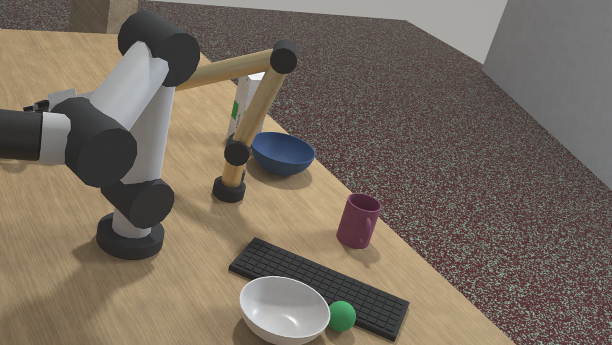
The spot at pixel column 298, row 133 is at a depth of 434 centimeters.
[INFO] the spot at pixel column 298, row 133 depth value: 434 centimeters.
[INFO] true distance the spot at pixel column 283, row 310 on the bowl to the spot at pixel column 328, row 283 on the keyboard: 13 centimeters.
